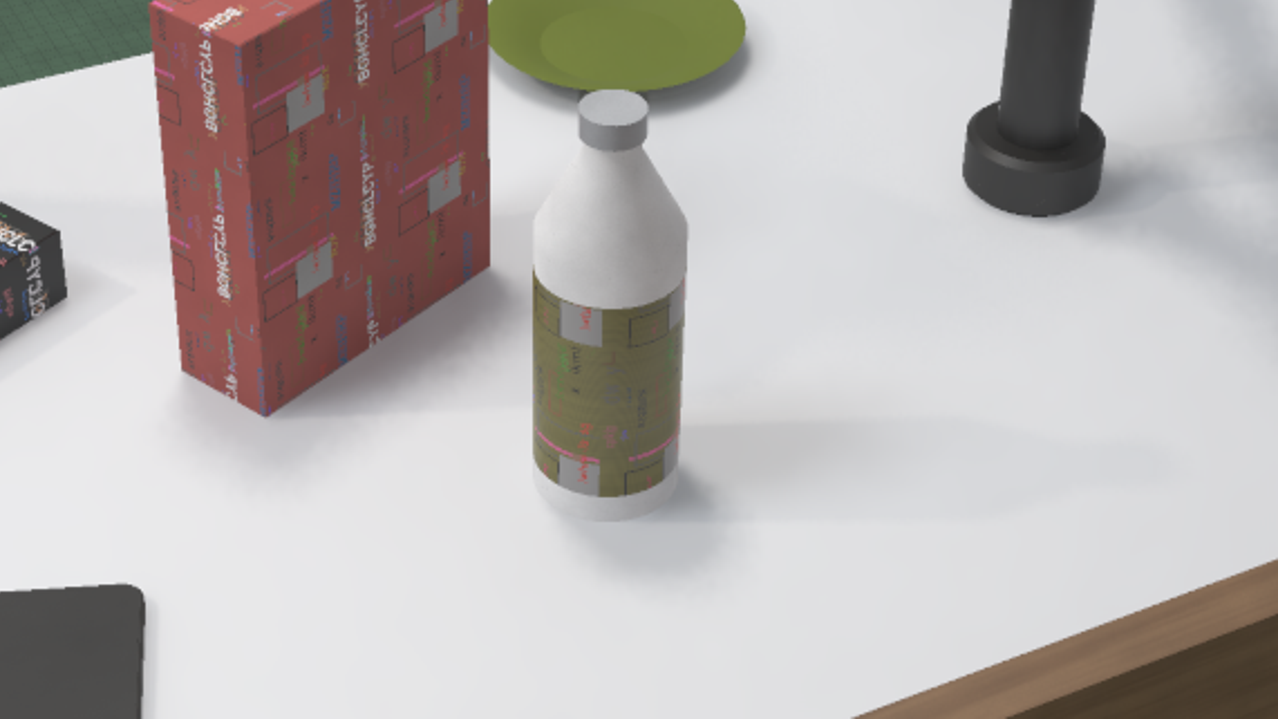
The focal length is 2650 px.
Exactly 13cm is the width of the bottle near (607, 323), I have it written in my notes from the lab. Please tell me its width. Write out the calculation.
True size ≈ 13.0 cm, as given
There's nothing to calculate: the width is 13.0 cm.
